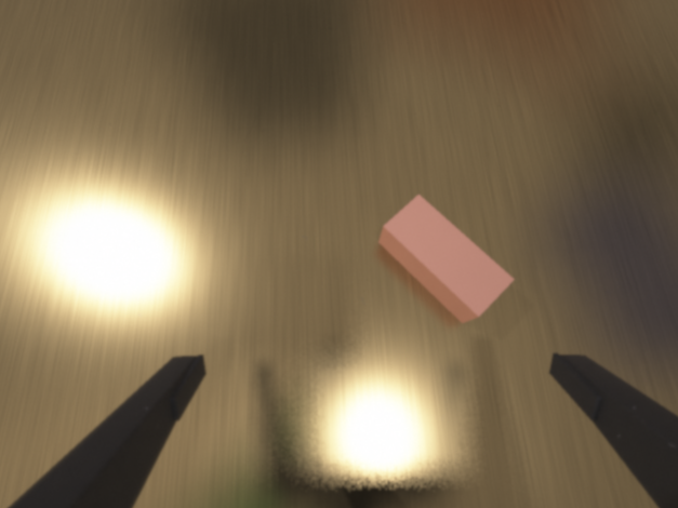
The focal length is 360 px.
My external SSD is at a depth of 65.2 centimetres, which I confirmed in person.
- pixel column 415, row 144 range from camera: 19.4 centimetres
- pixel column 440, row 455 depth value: 14.7 centimetres
